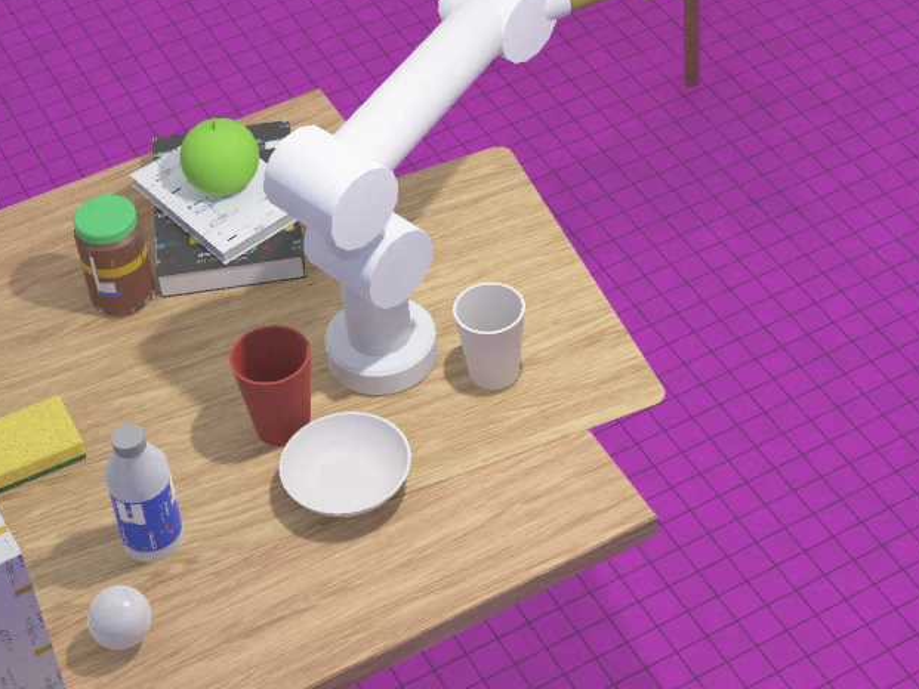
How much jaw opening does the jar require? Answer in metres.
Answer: Looks like 0.07 metres.
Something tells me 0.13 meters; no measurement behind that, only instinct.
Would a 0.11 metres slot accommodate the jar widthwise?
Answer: yes
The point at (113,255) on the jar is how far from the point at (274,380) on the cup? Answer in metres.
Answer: Just about 0.22 metres.
